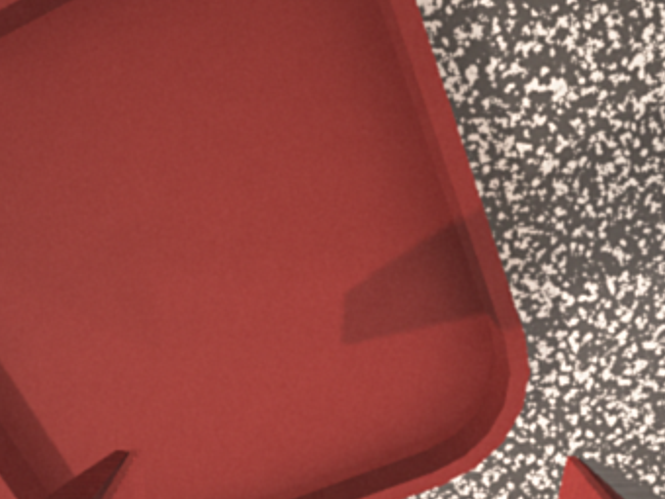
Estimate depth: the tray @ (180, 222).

15.5 centimetres.

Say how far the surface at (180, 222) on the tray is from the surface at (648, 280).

15 centimetres.

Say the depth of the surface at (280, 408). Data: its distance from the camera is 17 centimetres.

17 centimetres.

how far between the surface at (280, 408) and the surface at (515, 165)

11 centimetres.

